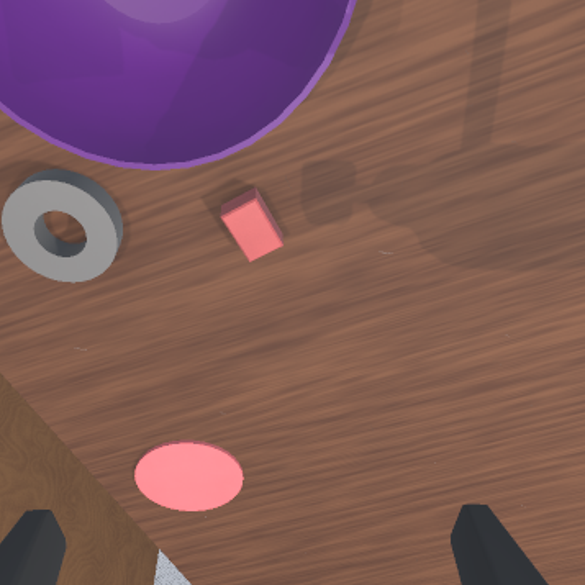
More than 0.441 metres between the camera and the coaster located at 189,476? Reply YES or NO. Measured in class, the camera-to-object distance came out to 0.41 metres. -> NO.
